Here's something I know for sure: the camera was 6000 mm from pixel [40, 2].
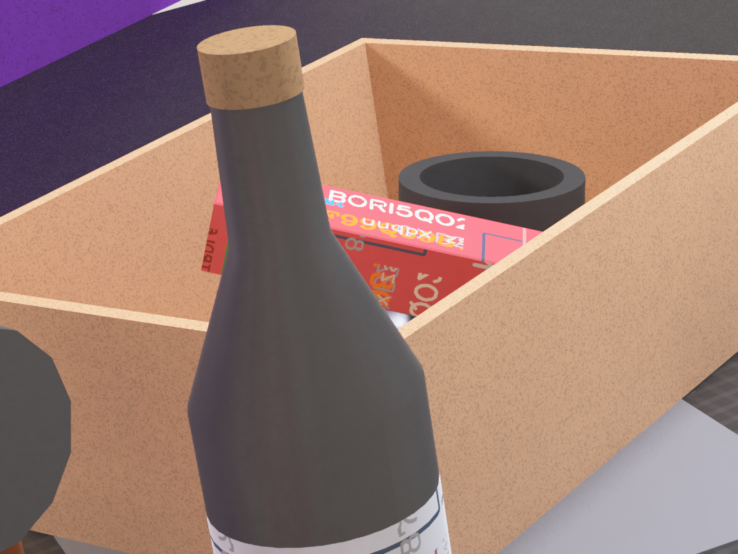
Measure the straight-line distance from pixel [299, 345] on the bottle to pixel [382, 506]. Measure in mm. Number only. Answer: 61
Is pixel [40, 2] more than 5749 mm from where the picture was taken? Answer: yes
